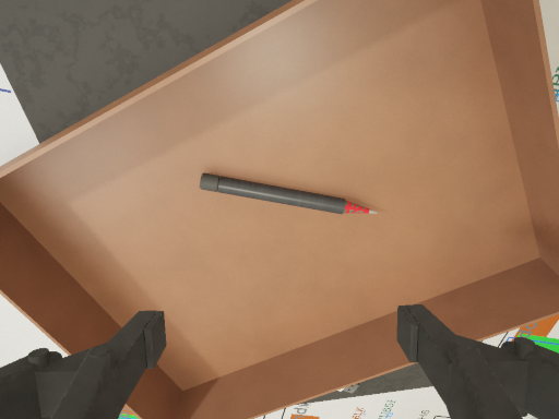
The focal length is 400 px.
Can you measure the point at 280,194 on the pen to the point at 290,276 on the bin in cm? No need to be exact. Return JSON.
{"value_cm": 7}

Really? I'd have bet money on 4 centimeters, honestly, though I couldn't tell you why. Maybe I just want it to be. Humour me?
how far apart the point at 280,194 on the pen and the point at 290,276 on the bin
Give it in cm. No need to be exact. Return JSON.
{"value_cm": 7}

